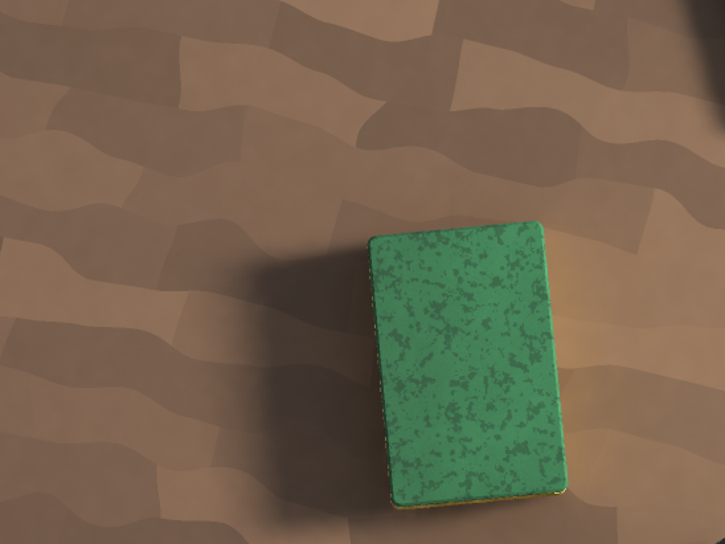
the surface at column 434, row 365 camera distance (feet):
5.3
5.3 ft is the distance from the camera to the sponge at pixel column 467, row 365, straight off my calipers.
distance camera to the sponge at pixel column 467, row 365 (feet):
5.3
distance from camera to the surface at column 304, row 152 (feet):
5.4
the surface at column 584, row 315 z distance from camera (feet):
5.4
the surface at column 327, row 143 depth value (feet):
5.4
